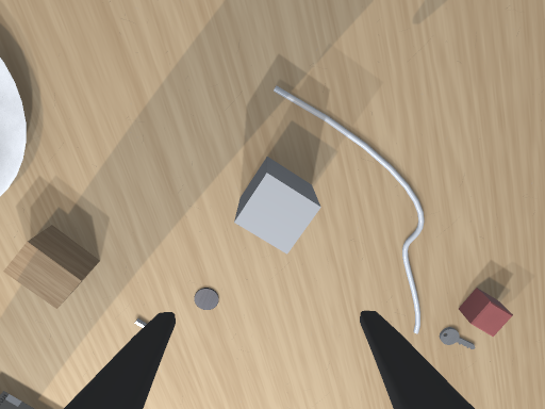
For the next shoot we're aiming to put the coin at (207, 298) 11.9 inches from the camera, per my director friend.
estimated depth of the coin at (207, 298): 15 inches
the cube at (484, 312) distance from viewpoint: 14.2 inches
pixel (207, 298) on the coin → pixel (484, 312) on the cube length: 10 inches
